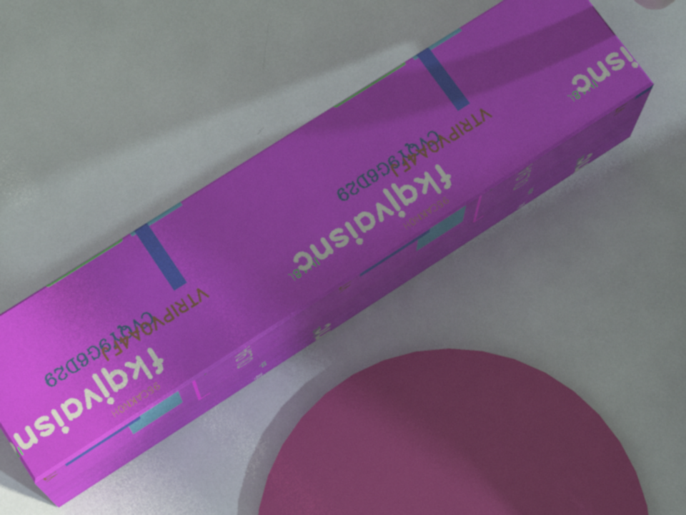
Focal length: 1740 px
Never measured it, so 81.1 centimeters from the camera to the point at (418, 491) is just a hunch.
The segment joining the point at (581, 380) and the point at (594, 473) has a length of 2.6 centimeters.
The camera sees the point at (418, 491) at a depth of 45.9 centimeters.
